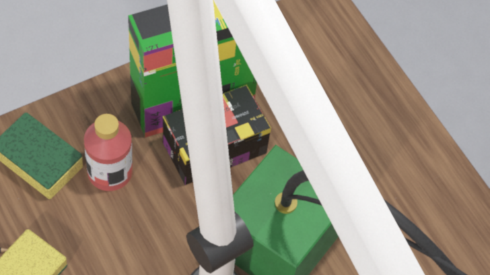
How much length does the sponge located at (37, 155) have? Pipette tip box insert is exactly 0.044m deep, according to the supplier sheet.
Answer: 0.11m
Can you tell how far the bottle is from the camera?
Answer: 1.47m
